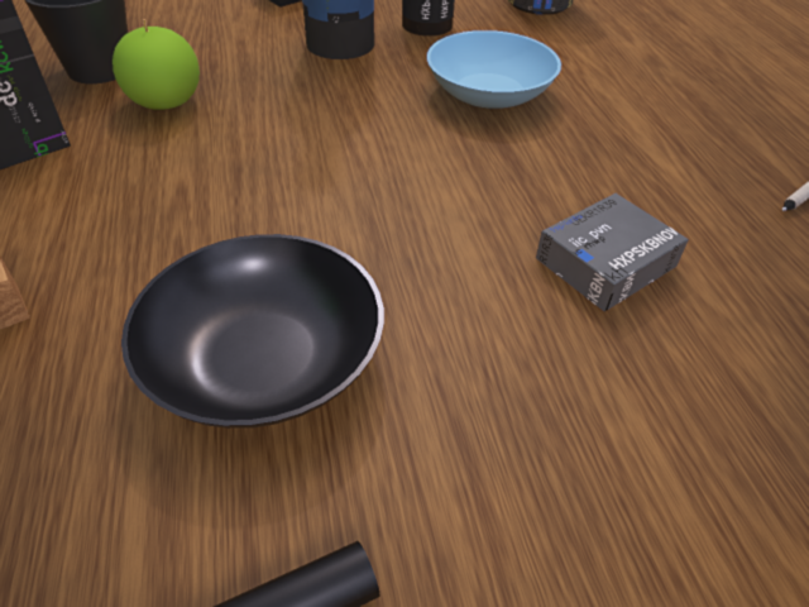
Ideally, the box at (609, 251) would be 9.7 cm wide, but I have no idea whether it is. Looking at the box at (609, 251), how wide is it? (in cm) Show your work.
Distance ≈ 45.6 cm
Edges: (571, 216), (652, 280)
Apparent size = √((652 − 571)² + (280 − 216)²) = 103 px
Focal length ≈ 640 px
Real size = distance × apparent size / focal length = 45.6 × 103 / 640 = 7.3 cm
